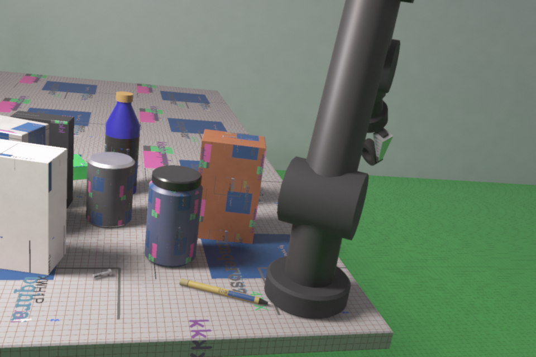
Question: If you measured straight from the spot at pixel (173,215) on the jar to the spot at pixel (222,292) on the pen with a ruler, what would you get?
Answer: 12.7 cm.

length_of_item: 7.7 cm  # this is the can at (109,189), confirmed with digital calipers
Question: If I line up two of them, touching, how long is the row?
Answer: 15.4 cm.

